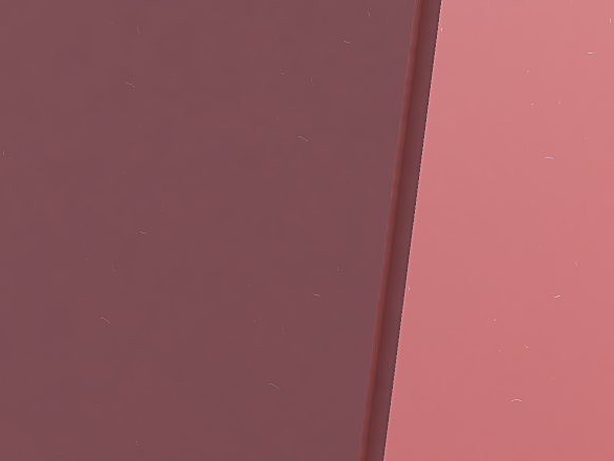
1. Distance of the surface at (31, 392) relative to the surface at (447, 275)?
0.165 m
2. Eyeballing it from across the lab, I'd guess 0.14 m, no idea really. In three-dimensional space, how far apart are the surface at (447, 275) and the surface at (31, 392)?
0.165 m
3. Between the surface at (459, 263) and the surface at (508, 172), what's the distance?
0.03 m
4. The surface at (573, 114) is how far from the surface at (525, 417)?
0.092 m
